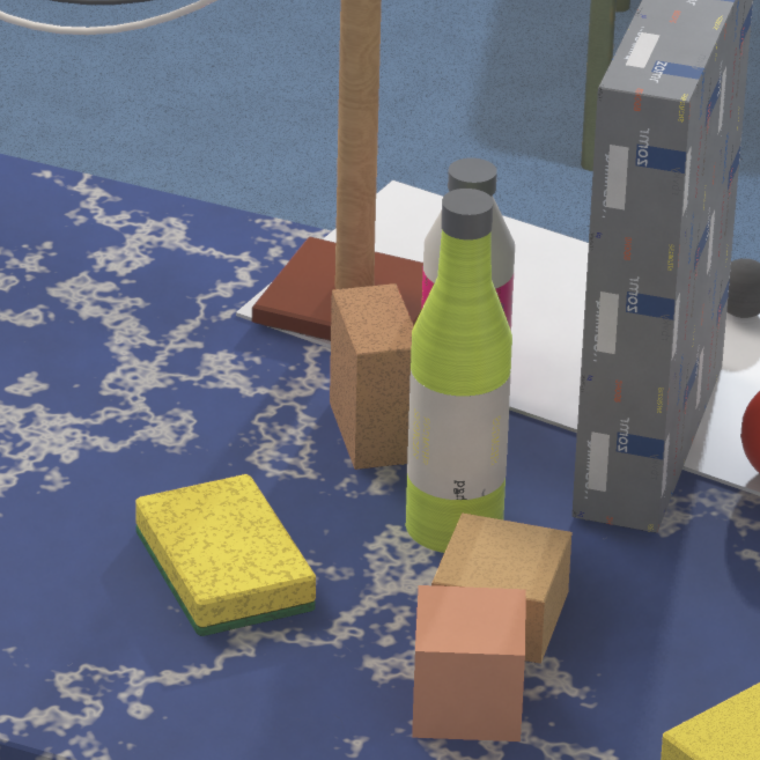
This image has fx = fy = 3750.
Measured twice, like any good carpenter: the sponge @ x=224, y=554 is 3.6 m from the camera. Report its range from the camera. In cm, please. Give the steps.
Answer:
Depth = 360.0 cm (as stated)
There's nothing to calculate: the depth is 360.0 cm.
